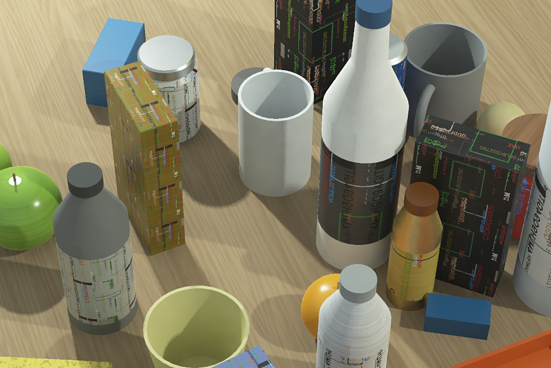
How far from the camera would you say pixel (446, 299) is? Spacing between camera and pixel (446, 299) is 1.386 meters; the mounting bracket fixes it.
1.386 meters.
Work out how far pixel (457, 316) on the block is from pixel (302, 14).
Approximately 0.416 meters.
